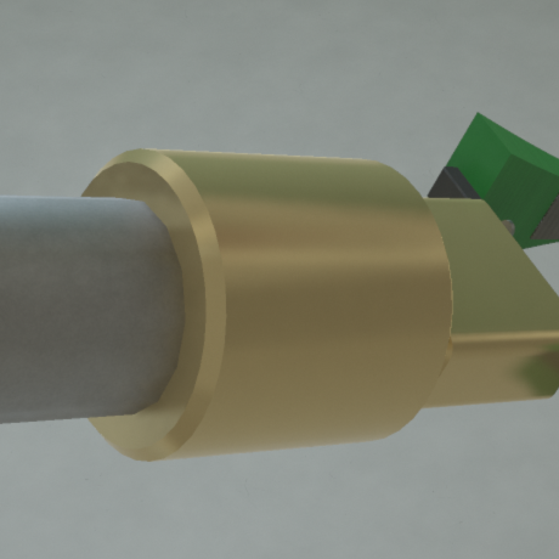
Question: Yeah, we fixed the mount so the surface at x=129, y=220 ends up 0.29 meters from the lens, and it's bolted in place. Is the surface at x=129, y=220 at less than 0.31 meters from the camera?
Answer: Yes

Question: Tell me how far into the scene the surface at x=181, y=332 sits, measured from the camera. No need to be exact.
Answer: 0.29 meters

